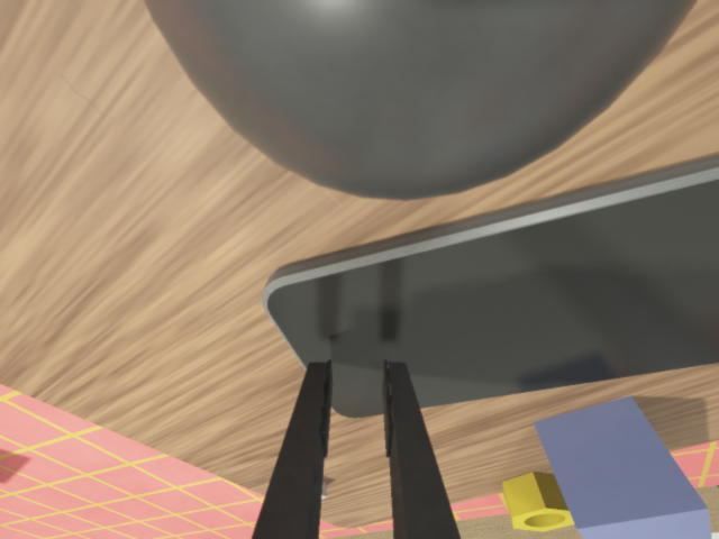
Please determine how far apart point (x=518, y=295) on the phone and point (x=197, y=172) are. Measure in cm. 9.1 cm.
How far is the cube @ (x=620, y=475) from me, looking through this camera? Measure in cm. 12.3 cm.
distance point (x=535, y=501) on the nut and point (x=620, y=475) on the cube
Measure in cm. 6.7 cm.
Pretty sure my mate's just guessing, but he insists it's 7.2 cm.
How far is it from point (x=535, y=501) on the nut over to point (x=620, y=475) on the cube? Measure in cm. 6.7 cm.
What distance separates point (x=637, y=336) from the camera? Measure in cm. 10.5 cm.
